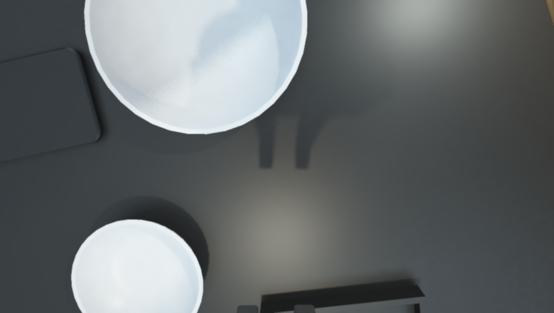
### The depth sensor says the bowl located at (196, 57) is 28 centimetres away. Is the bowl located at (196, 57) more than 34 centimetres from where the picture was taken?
No

